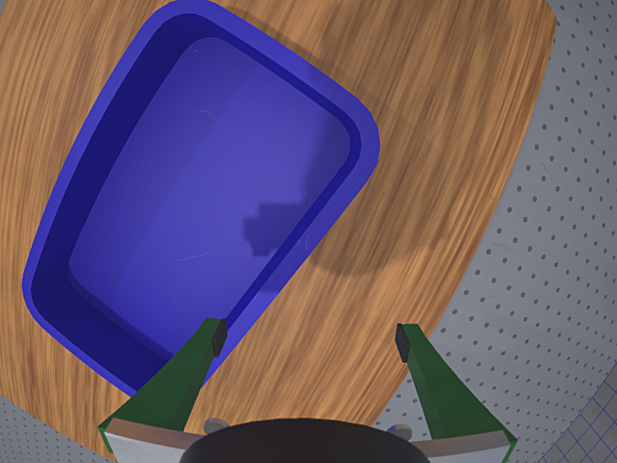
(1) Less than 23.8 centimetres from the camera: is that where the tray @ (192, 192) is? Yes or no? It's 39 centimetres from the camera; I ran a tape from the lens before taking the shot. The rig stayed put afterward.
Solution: no
